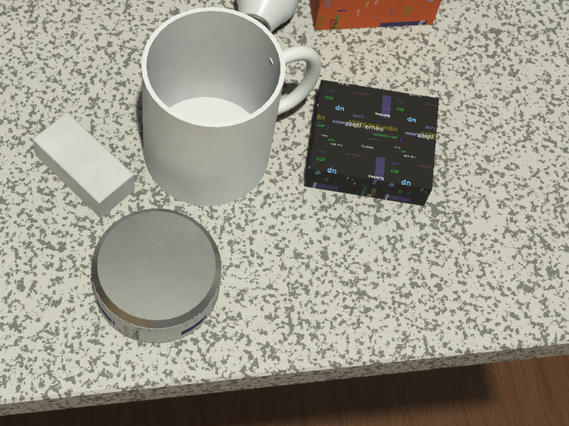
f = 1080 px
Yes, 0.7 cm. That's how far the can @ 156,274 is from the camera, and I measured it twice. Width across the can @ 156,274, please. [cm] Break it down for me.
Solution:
0.7 cm can't be right, so I'll go by the picture.
Depth ~ 69.6 cm
Edges: (92, 275), (220, 275)
Size in the image = 220 - 92 = 128 px
Physical size = depth * size in the image / focal length = 69.6 * 128 / 1080 = 8.2 cm
